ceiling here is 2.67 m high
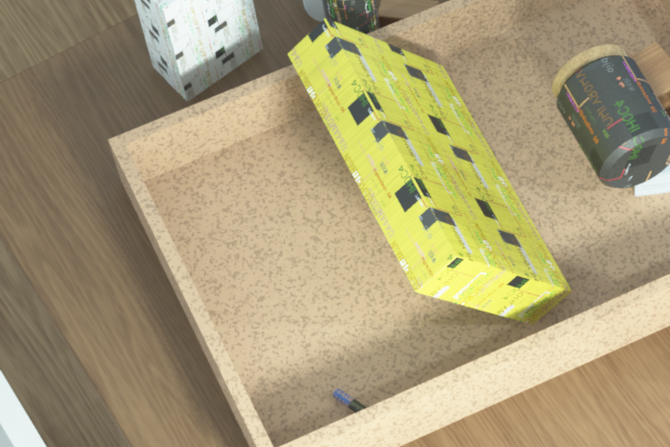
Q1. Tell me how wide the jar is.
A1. It measures about 0.09 m.

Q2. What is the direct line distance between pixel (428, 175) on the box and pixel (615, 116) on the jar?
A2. I get 0.2 m.

